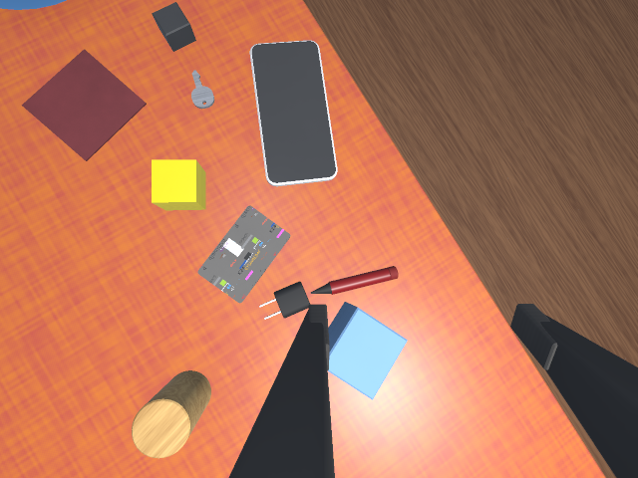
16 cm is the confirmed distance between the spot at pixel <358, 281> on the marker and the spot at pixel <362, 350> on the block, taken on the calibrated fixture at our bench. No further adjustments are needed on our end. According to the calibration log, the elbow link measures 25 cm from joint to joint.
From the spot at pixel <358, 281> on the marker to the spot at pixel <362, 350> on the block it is 16 cm.
